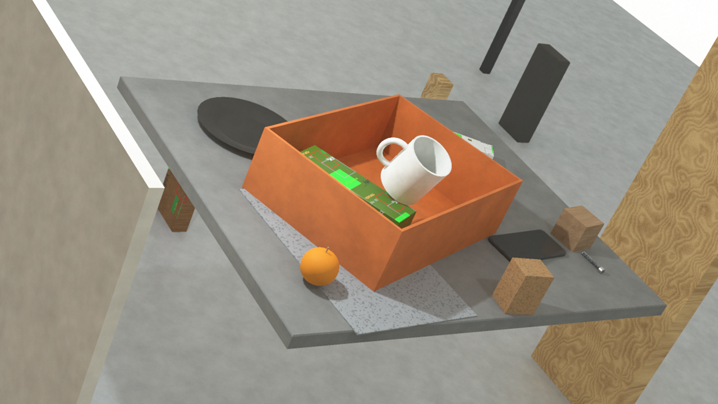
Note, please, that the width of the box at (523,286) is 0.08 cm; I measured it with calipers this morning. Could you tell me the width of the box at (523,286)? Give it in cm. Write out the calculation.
0.08 cm can't be right, so I'll go by the picture.
Depth: about 191.1 cm
Opposite edges: (503, 275), (542, 298)
Span in the image = sqrt((542 - 503)^2 + (298 - 275)^2) = 45 px
Focal length: about 1140 px
Real span = depth * span in the image / focal length = 191.1 * 45 / 1140 = 7.5 cm
